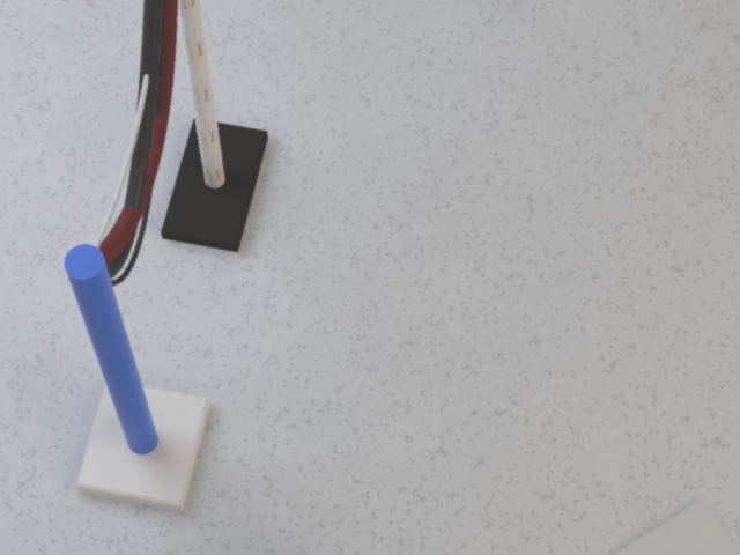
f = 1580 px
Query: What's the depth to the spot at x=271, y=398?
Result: about 46 inches
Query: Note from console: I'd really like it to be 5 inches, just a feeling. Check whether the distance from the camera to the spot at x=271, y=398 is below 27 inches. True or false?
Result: false
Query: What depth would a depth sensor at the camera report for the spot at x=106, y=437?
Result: about 44 inches
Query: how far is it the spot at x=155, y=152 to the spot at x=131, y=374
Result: about 6 inches
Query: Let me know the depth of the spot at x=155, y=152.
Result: about 39 inches
